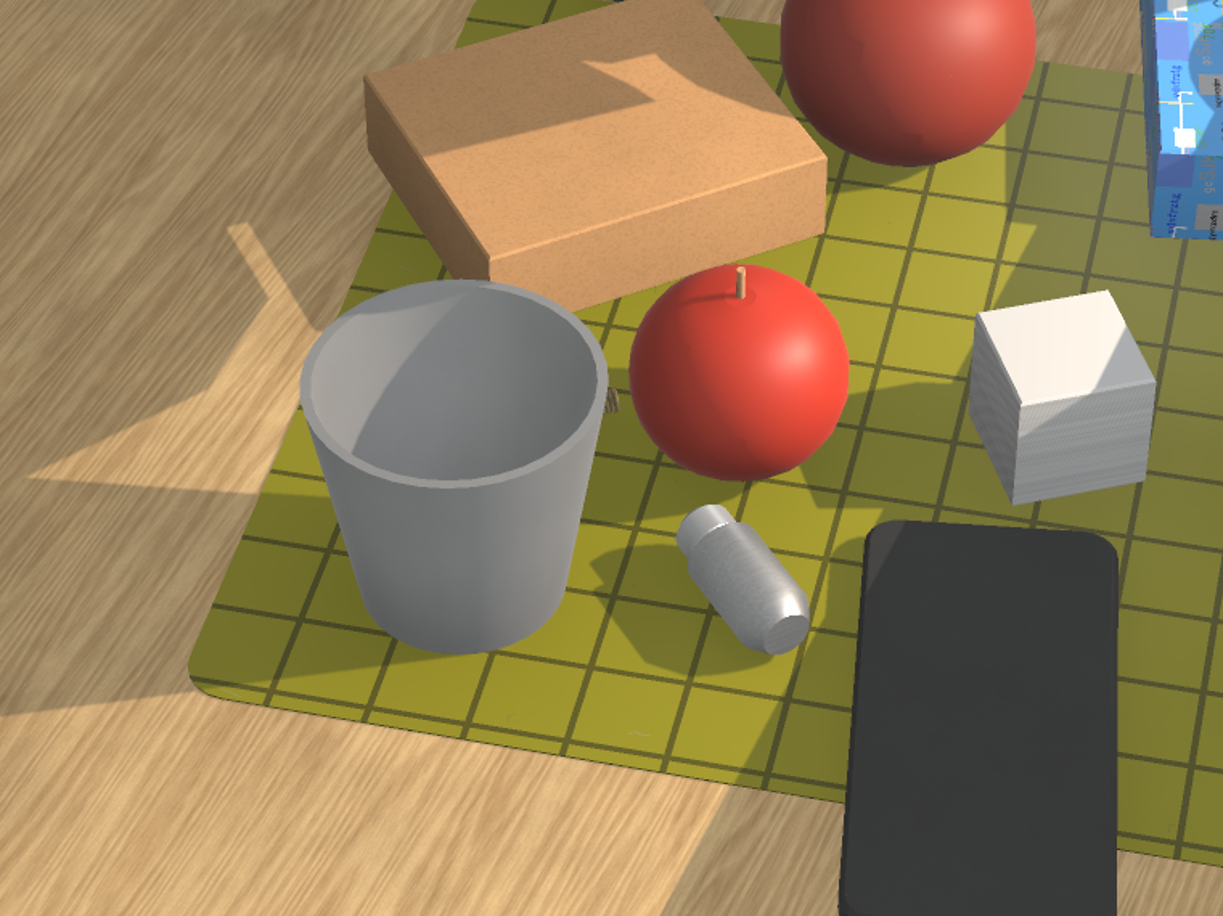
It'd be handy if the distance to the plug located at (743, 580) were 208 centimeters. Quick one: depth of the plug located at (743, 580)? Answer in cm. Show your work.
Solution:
Physical size ~ 2.2 cm
Endpoints: (712, 603), (774, 554)
Size in the image = sqrt((774 - 712)**2 + (603 - 554)**2) = 79 px
Focal length ~ 3890 px
Depth = focal length * physical size / size in the image = 3890 * 2.2 / 79 = 108.3 cm
